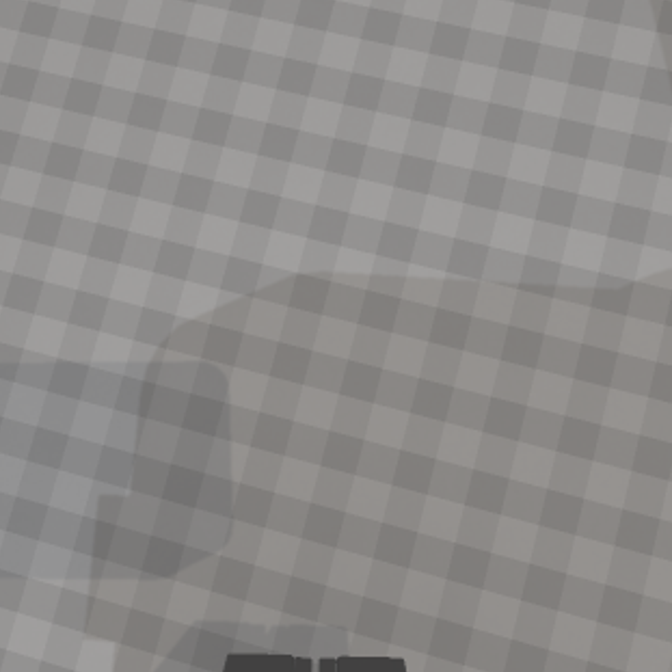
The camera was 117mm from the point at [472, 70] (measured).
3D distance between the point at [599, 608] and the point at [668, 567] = 9mm
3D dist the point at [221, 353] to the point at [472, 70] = 45mm
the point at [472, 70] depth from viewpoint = 117mm
